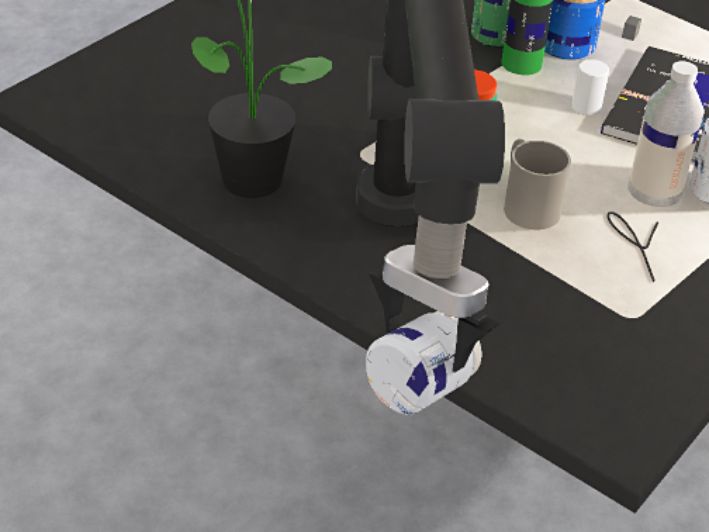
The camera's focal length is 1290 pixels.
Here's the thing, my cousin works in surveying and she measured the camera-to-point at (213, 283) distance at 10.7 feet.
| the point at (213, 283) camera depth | 10.7 feet |
